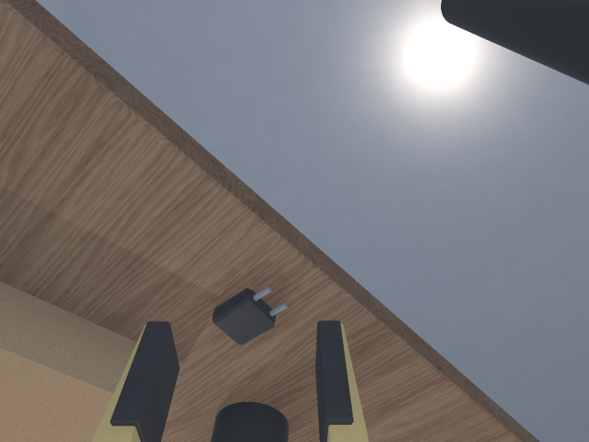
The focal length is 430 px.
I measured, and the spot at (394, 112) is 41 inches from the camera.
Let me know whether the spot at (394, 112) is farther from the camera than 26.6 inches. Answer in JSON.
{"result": true}
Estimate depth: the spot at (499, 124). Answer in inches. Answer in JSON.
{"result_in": 41.1}
